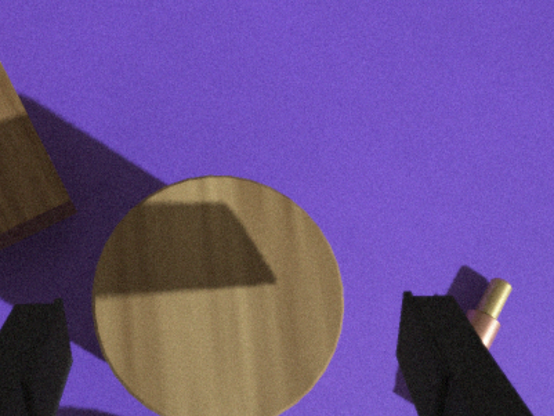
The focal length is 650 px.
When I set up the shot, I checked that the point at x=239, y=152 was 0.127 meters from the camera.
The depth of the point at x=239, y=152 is 0.127 meters.
